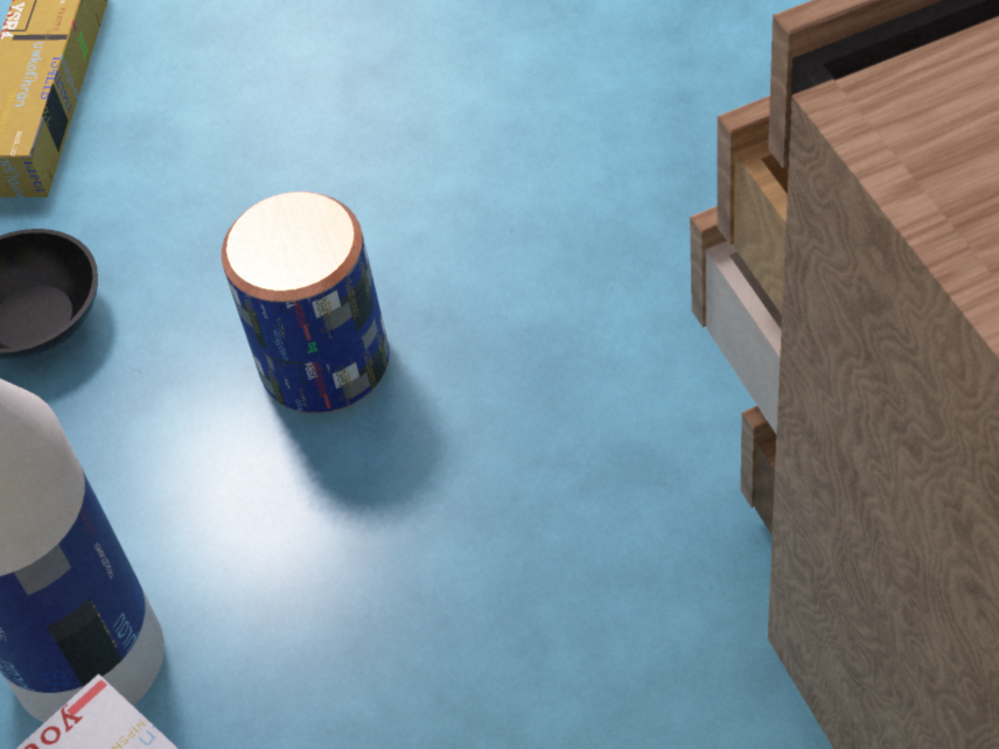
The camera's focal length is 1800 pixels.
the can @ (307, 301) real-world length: 13 cm
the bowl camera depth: 106 cm
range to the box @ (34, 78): 112 cm
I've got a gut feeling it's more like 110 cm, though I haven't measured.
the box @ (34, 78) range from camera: 112 cm
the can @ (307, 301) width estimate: 7 cm
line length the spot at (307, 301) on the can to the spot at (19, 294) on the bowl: 24 cm
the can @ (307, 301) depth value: 92 cm
